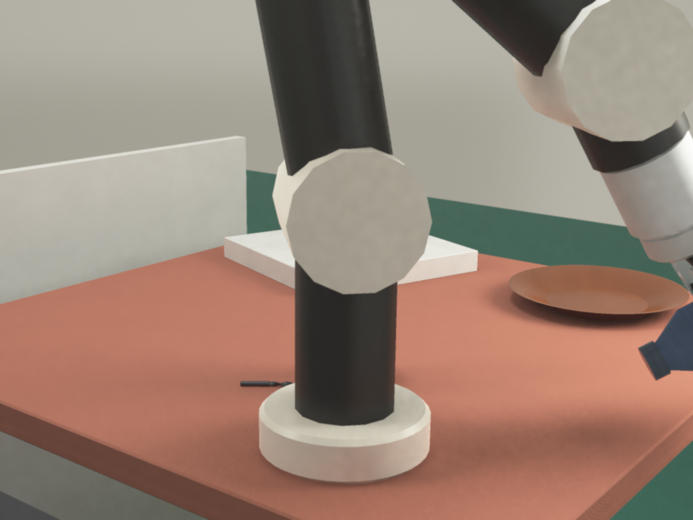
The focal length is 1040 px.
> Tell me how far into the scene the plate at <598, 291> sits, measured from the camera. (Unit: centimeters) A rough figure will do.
123 cm
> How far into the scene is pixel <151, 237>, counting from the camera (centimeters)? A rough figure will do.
152 cm
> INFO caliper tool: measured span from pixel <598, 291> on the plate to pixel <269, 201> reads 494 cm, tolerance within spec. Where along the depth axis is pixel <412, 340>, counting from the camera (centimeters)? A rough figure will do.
106 cm
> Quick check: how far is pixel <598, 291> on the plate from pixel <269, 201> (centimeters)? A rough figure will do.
494 cm
